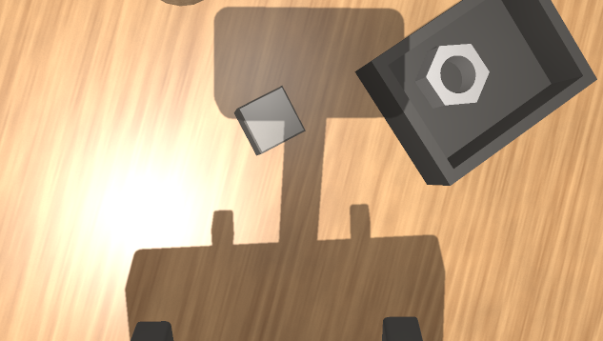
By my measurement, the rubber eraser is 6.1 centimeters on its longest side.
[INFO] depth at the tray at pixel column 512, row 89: 42.1 centimeters
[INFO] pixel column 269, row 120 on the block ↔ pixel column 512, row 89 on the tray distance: 17.9 centimeters
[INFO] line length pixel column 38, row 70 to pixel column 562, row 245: 37.1 centimeters
